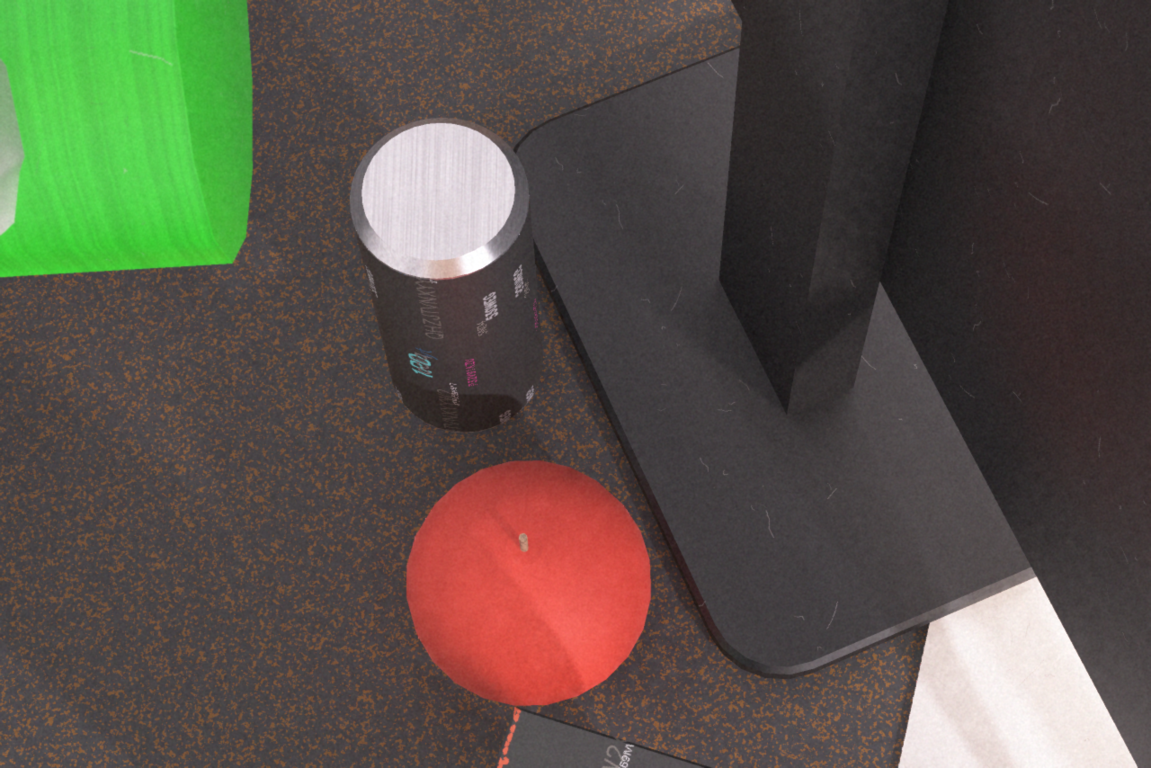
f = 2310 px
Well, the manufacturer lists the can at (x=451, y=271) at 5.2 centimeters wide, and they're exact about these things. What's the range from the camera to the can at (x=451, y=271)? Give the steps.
Real span = 5.2 cm (your figure)
Opposite edges: (370, 295), (533, 255)
Span in the image = √((533 − 370)² + (295 − 255)²) = 168 px
Depth = focal length × real span / span in the image = 2310 × 5.2 / 168 = 71.5 cm
